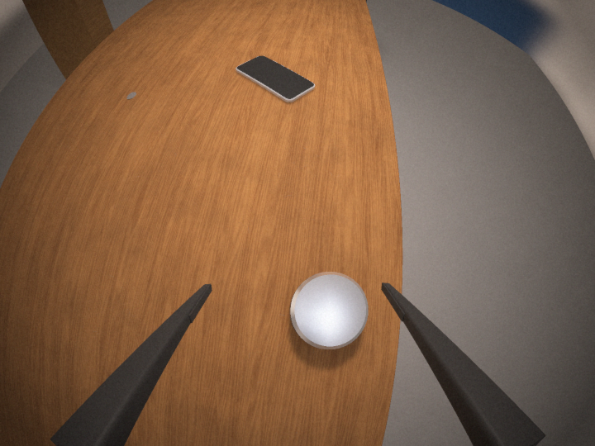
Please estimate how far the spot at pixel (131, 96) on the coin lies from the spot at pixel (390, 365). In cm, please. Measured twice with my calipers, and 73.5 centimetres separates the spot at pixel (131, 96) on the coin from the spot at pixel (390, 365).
73.5 centimetres
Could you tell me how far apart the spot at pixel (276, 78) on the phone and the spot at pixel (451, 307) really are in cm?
123.7 centimetres
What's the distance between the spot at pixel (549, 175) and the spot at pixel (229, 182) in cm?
285.5 centimetres
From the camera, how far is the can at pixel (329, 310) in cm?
28.6 centimetres
